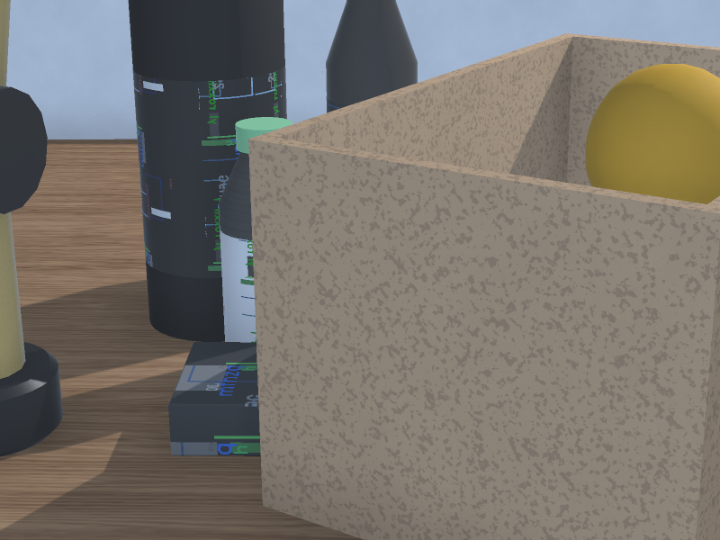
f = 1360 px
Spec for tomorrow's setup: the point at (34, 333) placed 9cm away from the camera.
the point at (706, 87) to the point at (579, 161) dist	16.9cm.
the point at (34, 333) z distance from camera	81.3cm.
